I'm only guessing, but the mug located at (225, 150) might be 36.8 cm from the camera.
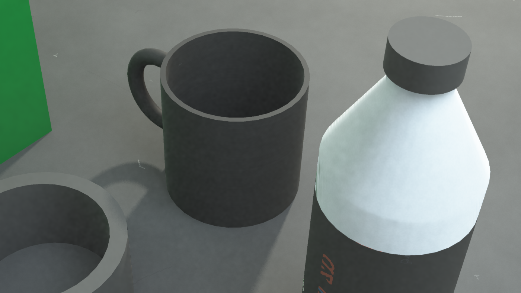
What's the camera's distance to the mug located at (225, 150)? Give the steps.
Physical span ≈ 8.6 cm
Endpoints: (163, 146), (306, 107)
Apparent span = sqrt((306 - 163)^2 + (146 - 107)^2) = 148 px
Focal length ≈ 840 px
Depth = focal length * physical span / apparent span = 840 * 8.6 / 148 = 48.8 cm
